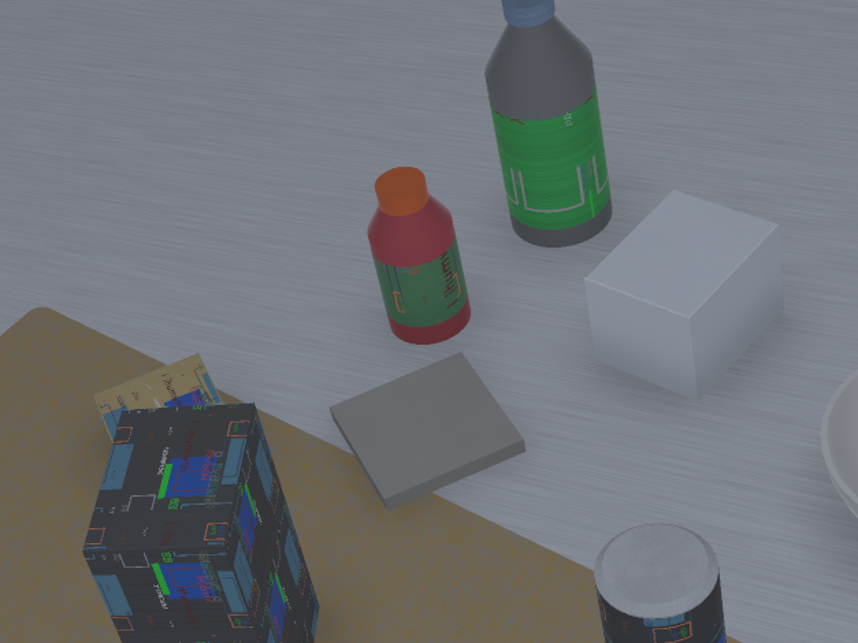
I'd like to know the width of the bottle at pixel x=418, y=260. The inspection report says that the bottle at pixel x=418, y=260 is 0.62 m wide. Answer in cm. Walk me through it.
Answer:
0.62 m can't be right, so I'll go by the picture.
Depth ≈ 111.7 cm
Opposite edges: (375, 264), (457, 246)
Size in the image = √((457 − 375)² + (264 − 246)²) = 84 px
Focal length ≈ 1890 px
True size = depth × size in the image / focal length = 111.7 × 84 / 1890 = 5.0 cm
